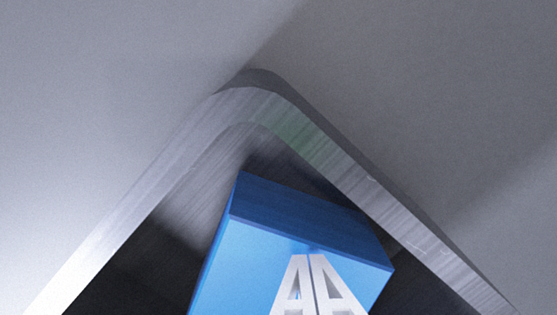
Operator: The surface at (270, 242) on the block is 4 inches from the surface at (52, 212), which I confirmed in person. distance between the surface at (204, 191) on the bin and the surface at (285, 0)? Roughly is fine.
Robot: around 3 inches
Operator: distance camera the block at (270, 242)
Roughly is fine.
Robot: around 4 inches
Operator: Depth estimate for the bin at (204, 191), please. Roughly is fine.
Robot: around 5 inches
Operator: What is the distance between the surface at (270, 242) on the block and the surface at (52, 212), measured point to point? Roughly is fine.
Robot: 4 inches
